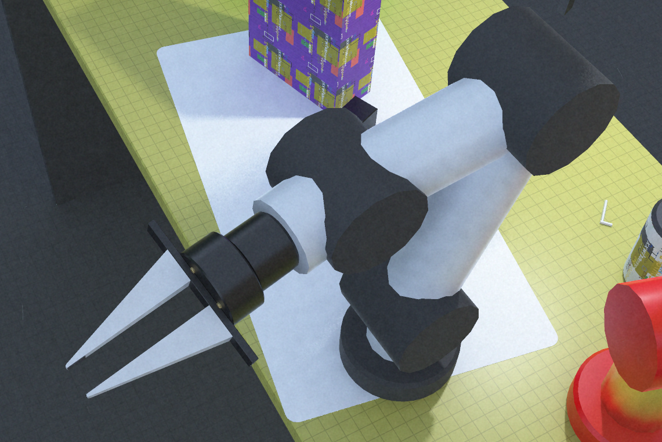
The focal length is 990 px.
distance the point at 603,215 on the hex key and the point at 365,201 49.9 cm.
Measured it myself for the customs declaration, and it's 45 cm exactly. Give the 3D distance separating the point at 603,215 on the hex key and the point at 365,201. 45 cm.
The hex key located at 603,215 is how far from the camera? 104.7 cm.
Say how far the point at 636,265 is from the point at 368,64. 36.2 cm.
